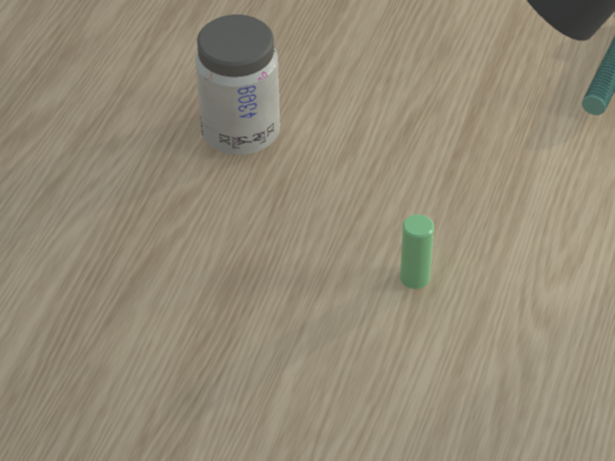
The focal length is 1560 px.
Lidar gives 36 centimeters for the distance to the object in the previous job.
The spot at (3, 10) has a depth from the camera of 130.9 centimeters.
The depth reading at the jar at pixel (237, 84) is 113.2 centimeters.
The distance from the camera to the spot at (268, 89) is 115 centimeters.
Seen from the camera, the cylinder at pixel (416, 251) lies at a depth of 107.1 centimeters.
